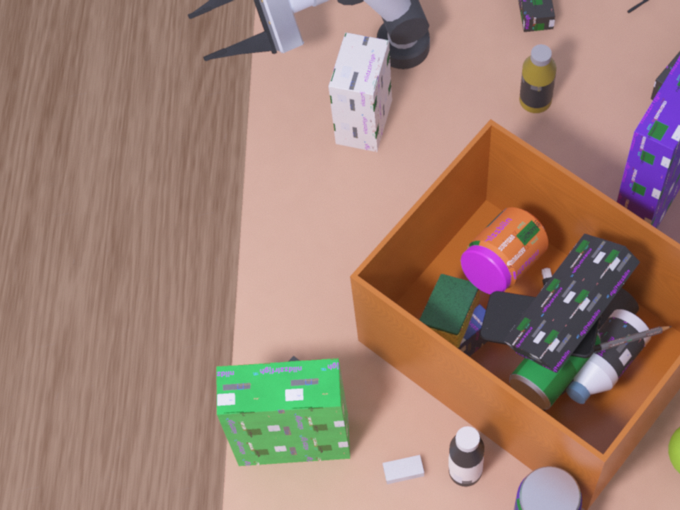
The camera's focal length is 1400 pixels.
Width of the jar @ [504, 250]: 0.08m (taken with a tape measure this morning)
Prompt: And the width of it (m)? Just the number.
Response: 0.08

